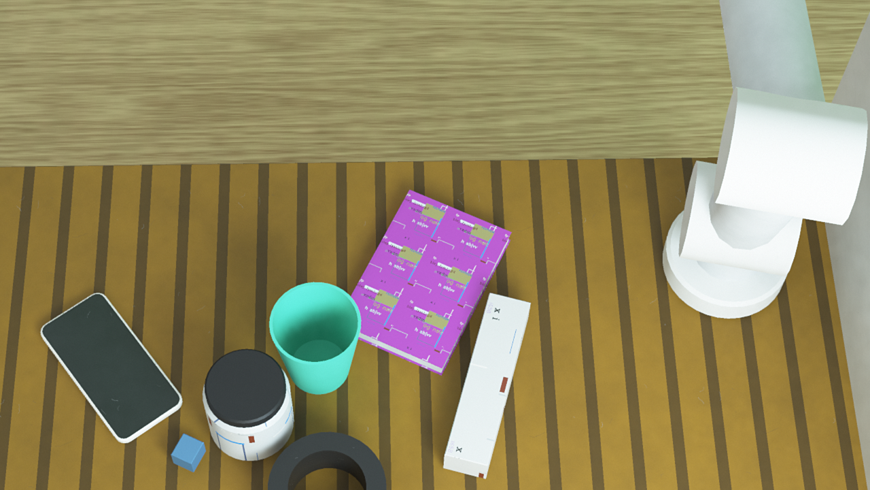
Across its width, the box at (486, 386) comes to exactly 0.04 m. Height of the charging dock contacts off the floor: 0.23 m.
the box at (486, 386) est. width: 0.04 m.
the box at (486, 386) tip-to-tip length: 0.17 m.
